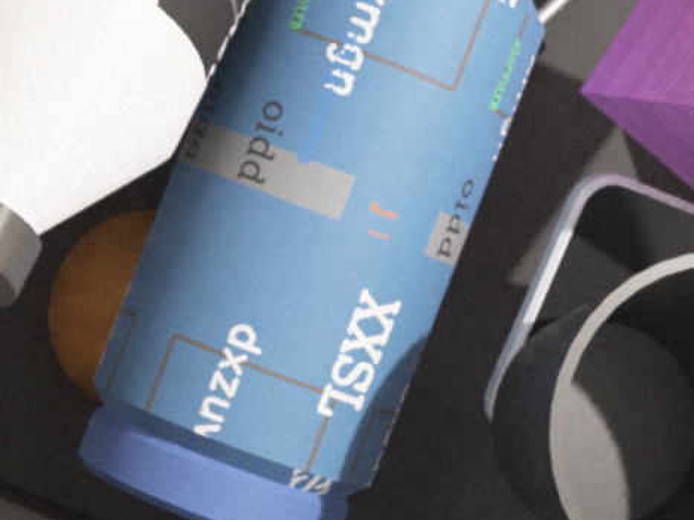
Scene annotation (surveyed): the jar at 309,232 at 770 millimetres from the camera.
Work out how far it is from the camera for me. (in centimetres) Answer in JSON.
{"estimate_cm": 77}
